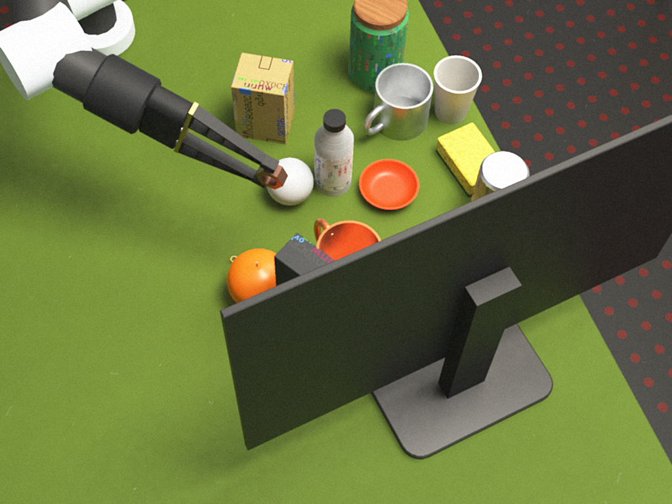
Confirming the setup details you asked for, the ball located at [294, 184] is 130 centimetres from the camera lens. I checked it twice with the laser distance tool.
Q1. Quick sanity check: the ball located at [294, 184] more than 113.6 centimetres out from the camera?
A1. yep

